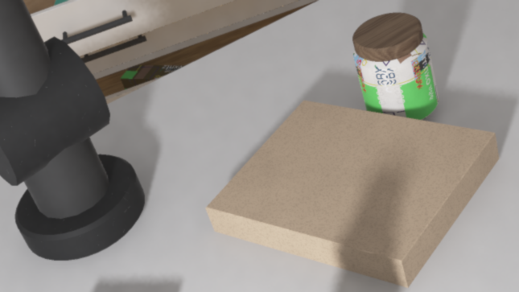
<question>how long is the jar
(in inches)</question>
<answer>It measures roughly 3.9 inches.</answer>
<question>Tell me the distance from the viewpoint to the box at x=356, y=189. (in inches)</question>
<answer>The box at x=356, y=189 sits about 34.1 inches away.</answer>
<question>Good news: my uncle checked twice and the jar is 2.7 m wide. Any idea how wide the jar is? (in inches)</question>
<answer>I think there's been a mix-up: it looks like 2.7 inches, not 2.7 m.</answer>
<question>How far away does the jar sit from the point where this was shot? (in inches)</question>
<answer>It's 36.1 inches away.</answer>
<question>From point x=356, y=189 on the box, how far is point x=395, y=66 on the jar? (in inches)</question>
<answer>It's about 5.2 inches.</answer>
